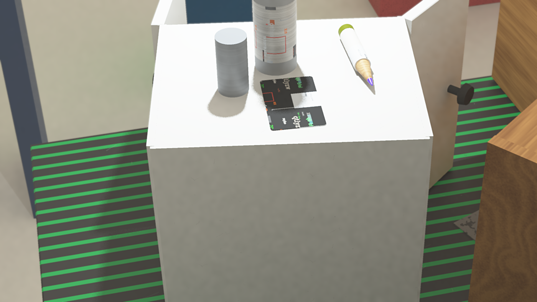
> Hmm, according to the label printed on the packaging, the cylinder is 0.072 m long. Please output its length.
0.072 m.
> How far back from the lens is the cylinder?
1.077 m from the camera.
